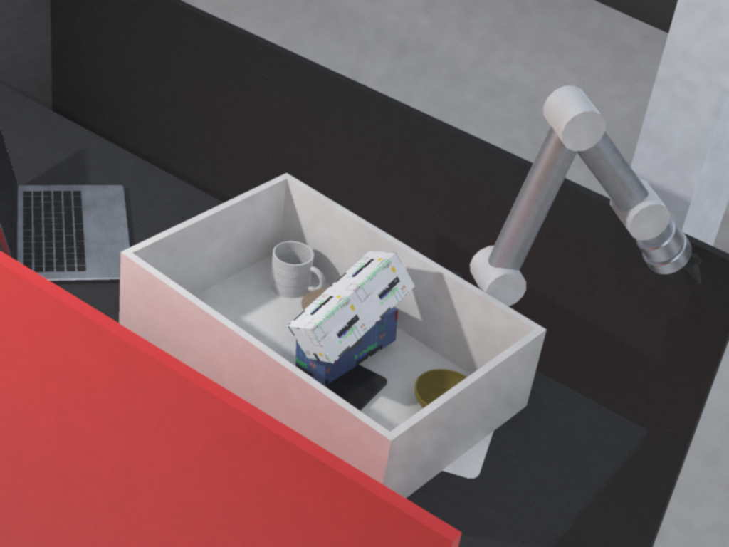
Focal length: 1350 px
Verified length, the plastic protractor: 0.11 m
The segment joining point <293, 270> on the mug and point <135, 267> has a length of 0.32 m.
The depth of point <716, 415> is 3.6 m.
